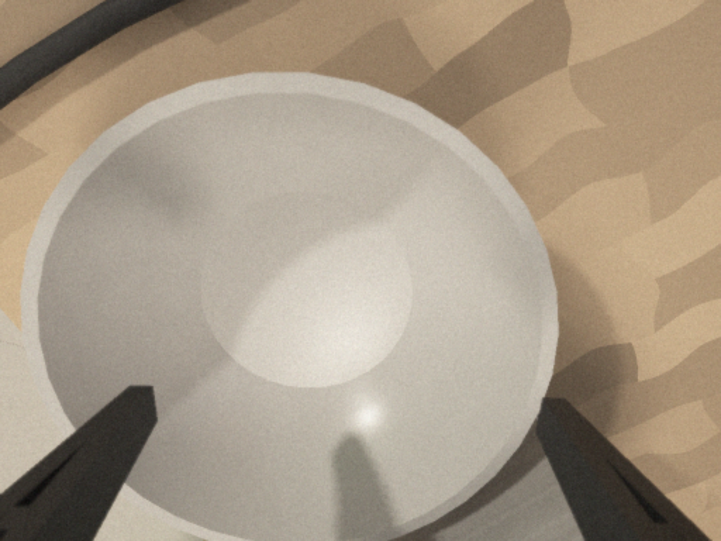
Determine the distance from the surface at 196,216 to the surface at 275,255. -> About 20 millimetres
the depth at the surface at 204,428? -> About 119 millimetres
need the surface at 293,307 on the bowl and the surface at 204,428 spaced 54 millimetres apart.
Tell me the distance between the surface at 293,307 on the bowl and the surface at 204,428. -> About 36 millimetres
